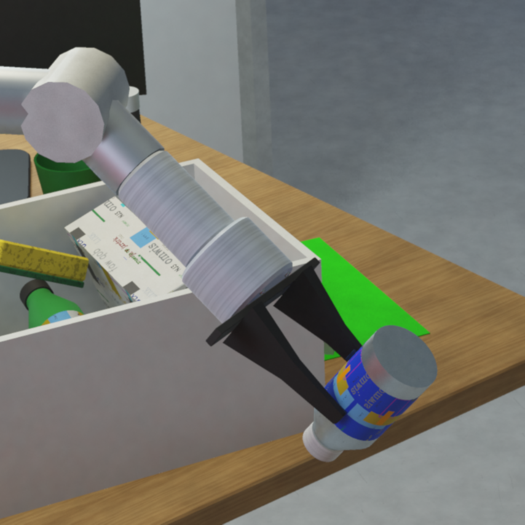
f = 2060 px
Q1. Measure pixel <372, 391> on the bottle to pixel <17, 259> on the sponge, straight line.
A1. 0.51 meters.

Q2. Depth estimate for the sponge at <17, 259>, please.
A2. 1.84 meters.

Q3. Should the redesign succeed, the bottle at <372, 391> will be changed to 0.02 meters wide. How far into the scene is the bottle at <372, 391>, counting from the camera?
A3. 1.41 meters.

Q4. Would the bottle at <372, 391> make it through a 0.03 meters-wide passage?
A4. No.

